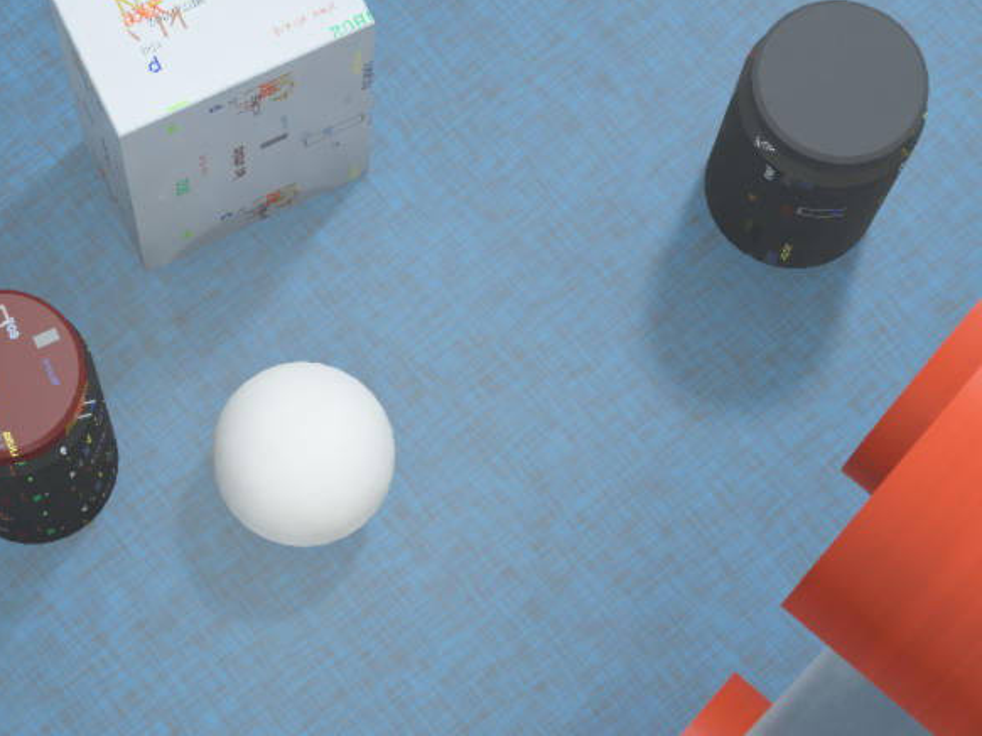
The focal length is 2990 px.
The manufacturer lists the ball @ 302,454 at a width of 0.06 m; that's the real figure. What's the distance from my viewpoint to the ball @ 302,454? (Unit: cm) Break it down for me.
Physical size = 6.0 cm (given)
Edges: (211, 454), (393, 454)
Size in pixels = 393 - 211 = 182 px
Depth = focal length · physical size / size in pixels = 2990 · 6.0 / 182 = 98.6 cm
